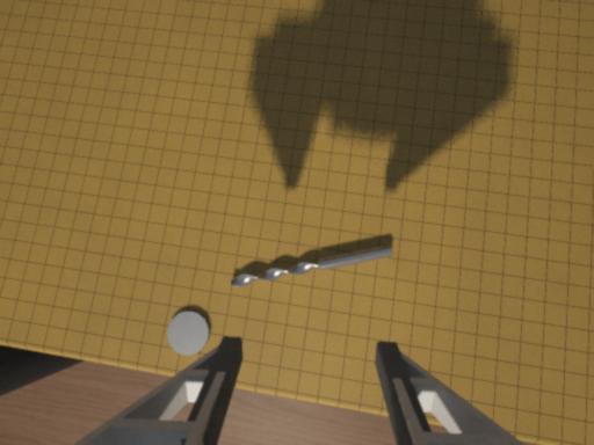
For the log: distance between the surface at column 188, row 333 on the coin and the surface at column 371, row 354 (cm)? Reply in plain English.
They're about 7.8 centimetres apart.
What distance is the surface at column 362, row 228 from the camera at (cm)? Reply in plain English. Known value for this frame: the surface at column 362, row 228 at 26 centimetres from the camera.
The camera is 26 centimetres from the surface at column 362, row 228.
